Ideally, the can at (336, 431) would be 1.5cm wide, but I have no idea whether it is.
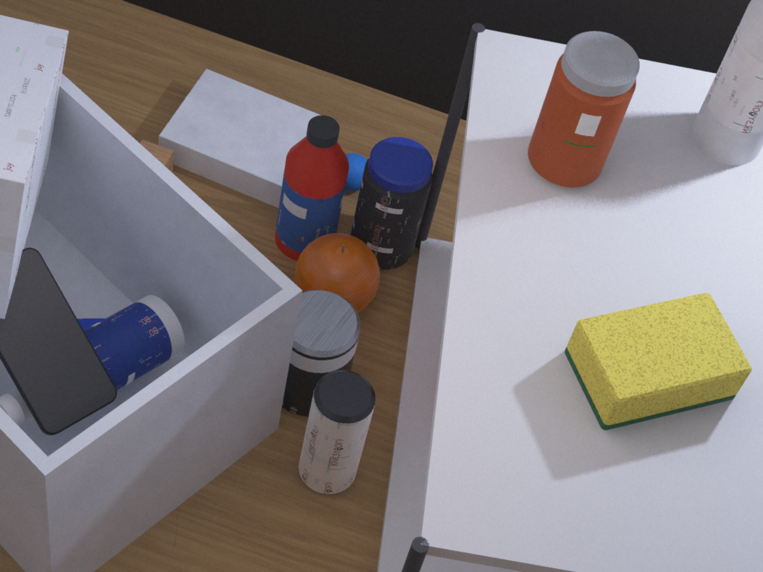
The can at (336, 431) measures 5.2cm across.
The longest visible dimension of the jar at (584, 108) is 12.9cm.
